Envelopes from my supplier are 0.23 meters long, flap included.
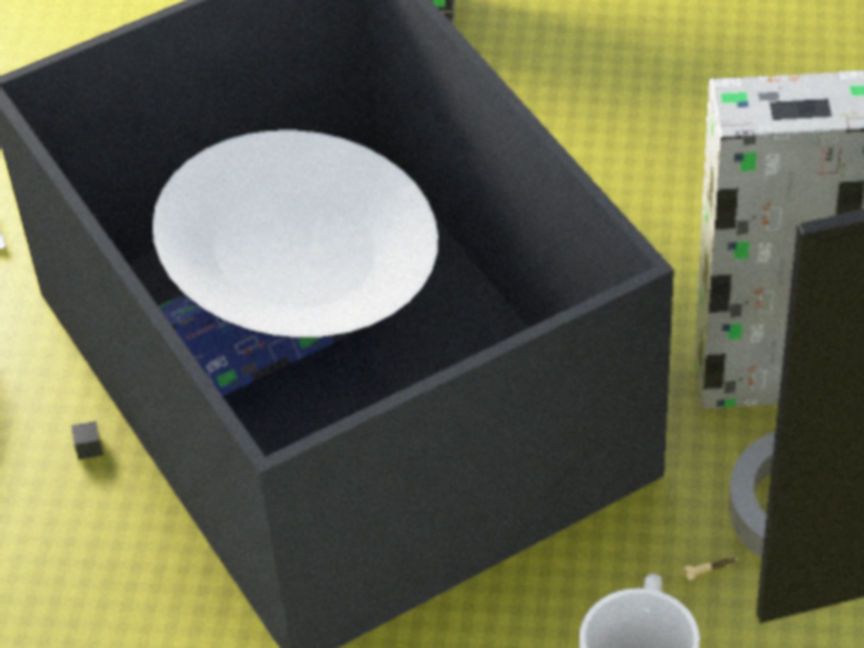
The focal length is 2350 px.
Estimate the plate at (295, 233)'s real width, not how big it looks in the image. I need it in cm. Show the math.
Distance ≈ 163.4 cm
Opposite edges: (154, 234), (436, 234)
Apparent size = 436 − 154 = 282 px
True size = distance × apparent size / focal length = 163.4 × 282 / 2350 = 19.6 cm
